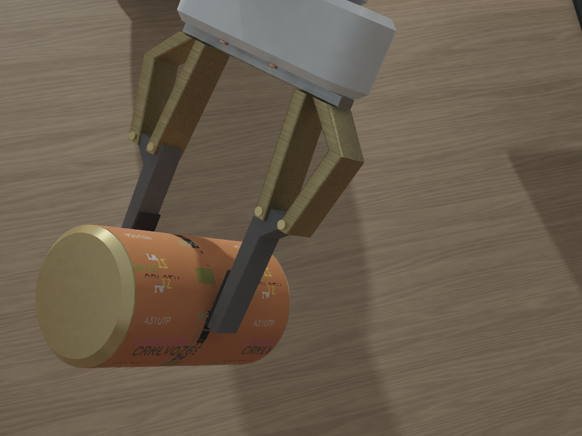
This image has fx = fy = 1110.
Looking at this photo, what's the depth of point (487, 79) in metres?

1.02

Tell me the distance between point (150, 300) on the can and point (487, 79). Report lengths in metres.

0.6

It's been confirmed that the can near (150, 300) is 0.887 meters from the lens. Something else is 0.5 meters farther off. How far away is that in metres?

1.387

